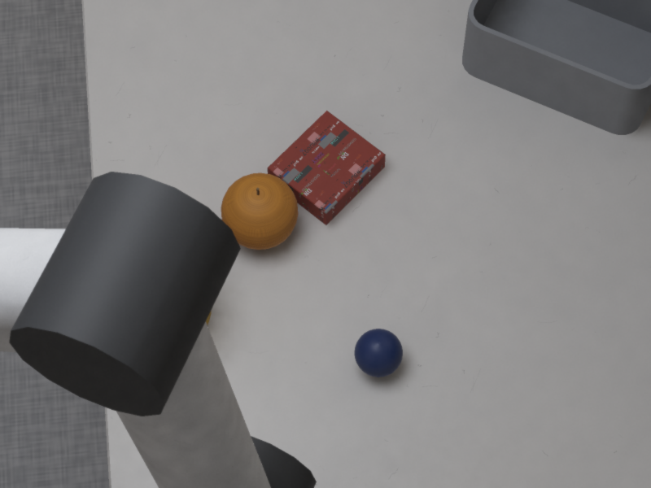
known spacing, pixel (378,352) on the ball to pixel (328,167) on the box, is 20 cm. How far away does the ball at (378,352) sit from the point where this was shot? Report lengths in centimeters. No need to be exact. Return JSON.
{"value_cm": 143}
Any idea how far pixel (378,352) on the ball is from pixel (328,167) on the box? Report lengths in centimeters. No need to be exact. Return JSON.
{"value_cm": 20}
